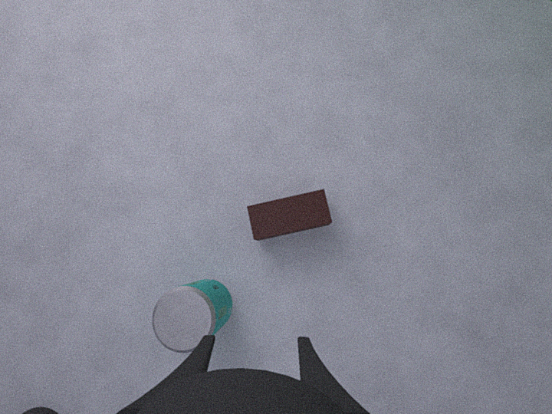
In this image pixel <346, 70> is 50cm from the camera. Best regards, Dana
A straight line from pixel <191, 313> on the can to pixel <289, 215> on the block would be 16.5cm long.
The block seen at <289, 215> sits 42.9cm from the camera.
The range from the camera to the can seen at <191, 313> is 36.4cm.
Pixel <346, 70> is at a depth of 50cm.
